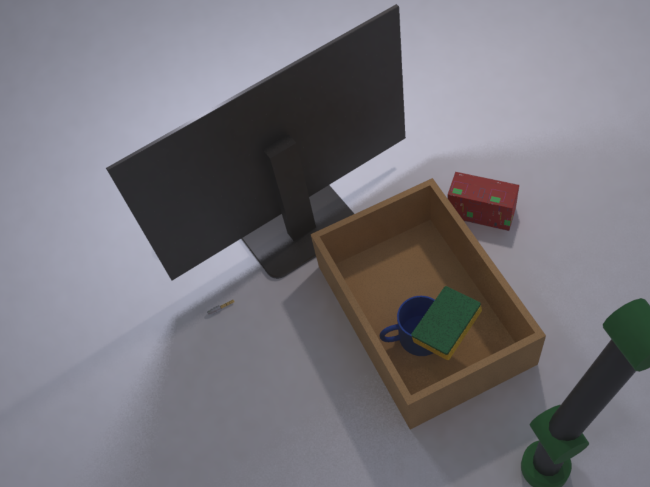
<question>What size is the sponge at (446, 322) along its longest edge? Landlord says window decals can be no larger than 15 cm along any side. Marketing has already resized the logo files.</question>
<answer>12 cm</answer>
